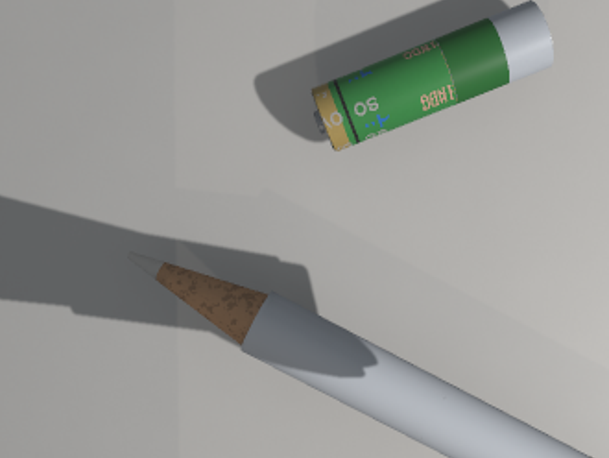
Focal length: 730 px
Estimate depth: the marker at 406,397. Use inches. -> 6.1 in
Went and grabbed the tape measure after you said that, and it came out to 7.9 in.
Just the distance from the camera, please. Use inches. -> 7.9 in
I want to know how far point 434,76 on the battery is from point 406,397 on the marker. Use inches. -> 3.5 in
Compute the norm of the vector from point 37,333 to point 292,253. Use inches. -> 3.2 in
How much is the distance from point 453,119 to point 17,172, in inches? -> 5.1 in
